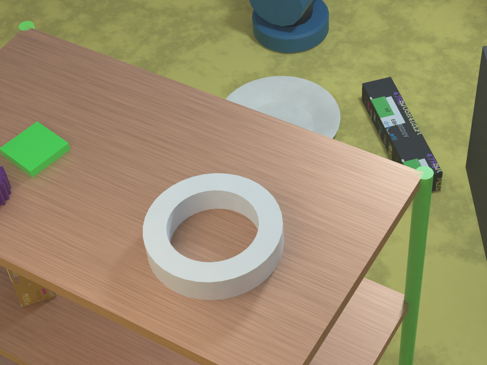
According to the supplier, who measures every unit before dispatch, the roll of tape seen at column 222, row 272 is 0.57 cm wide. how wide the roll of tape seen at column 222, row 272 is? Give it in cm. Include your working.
0.57 cm can't be right, so I'll go by the picture.
Depth ≈ 80.9 cm
Endpoints: (144, 242), (282, 230)
Size in pixels = √((282 - 144)² + (242 - 230)²) = 139 px
Focal length ≈ 1000 px
Physical size = depth · size in pixels / focal length = 80.9 · 139 / 1000 = 11.2 cm
